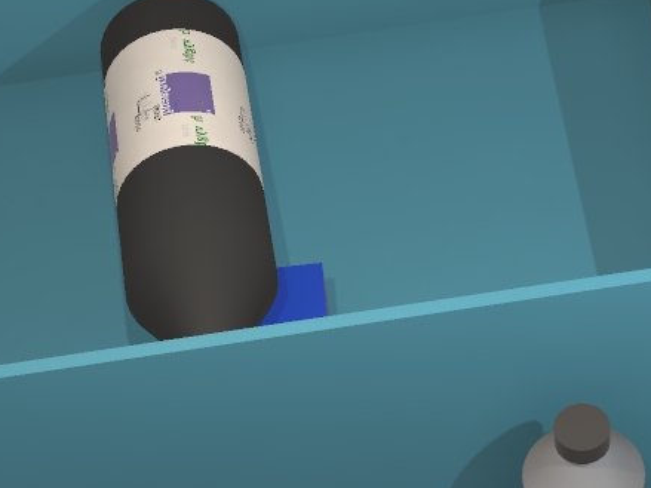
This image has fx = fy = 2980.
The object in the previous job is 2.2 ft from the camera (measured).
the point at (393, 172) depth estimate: 6.1 ft.
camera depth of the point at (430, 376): 5.2 ft.
